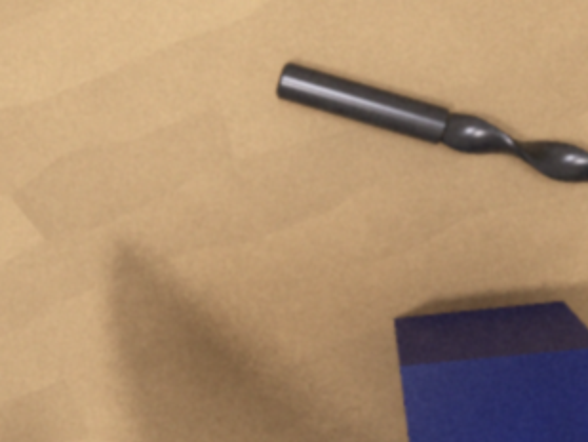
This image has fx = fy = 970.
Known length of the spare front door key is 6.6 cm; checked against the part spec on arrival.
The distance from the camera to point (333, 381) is 18 cm.
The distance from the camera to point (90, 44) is 17 cm.
